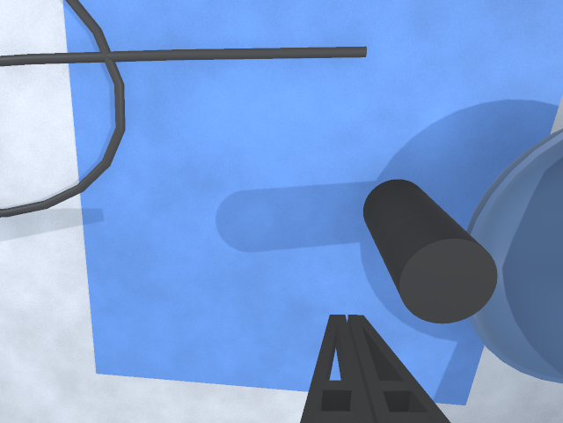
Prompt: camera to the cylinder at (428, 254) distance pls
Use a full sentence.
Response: The z-distance from the camera to the cylinder at (428, 254) is 14.8 cm.

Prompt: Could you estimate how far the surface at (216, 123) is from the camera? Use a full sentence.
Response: Along the camera's viewing axis, the surface at (216, 123) is 21.6 cm out.

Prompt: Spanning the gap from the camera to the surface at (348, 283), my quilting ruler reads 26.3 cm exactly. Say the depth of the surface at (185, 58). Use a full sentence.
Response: Relative to the camera, the surface at (185, 58) sits at a depth of 21.4 cm.

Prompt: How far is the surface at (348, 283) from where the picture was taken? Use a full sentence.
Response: The camera depth at the surface at (348, 283) is 26.3 cm.

